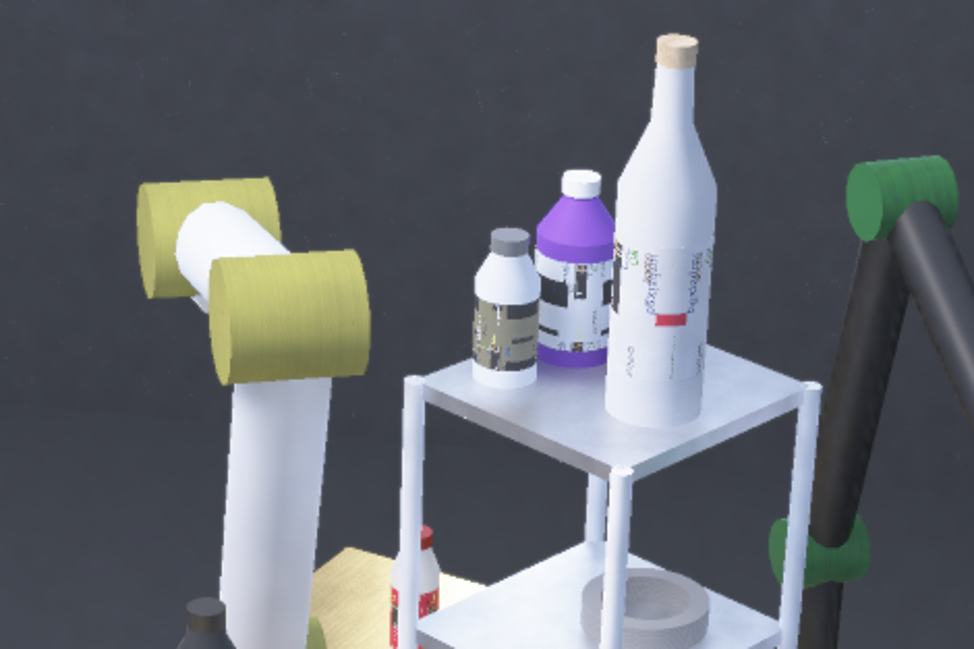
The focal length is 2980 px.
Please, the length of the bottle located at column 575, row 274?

0.16 m.

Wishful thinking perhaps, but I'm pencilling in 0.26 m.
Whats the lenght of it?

0.16 m.

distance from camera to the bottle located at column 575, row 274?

2.37 m.

